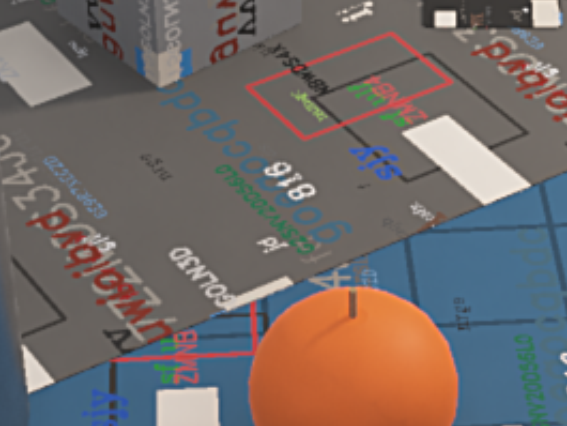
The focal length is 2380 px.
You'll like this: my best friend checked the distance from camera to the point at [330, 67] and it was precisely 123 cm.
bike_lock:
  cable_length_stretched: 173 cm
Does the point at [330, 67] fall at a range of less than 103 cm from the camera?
no

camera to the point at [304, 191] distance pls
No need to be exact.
115 cm

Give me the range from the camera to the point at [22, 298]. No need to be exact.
109 cm

